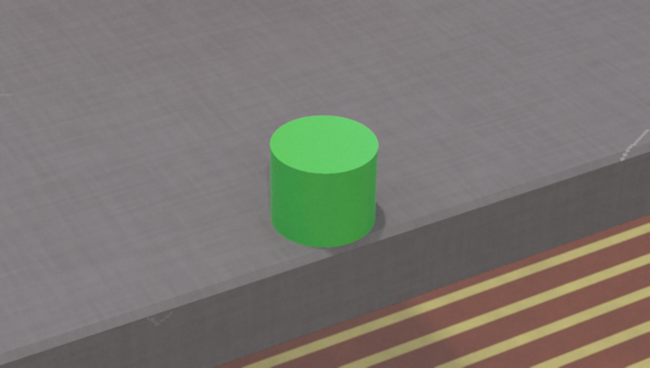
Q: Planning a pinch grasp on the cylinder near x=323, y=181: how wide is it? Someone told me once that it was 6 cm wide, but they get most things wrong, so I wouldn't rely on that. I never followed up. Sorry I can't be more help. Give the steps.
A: Distance from the camera ≈ 42.4 cm
Edges: (270, 181), (375, 181)
Size in pixels = 375 − 270 = 105 px
Focal length ≈ 1480 px
Physical size = distance from the camera × size in pixels / focal length = 42.4 × 105 / 1480 = 3.0 cm
